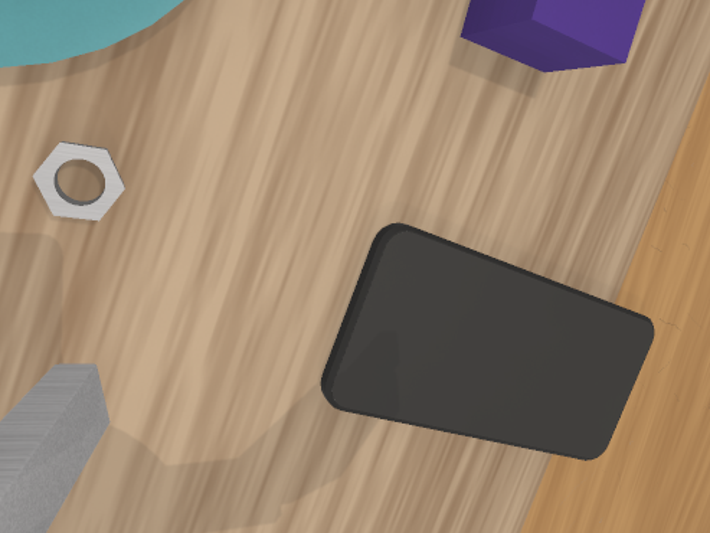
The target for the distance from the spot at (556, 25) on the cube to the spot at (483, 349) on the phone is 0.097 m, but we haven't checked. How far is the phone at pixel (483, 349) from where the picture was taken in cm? About 21.8 cm.
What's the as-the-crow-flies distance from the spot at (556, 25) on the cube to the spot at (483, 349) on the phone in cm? About 11.4 cm.
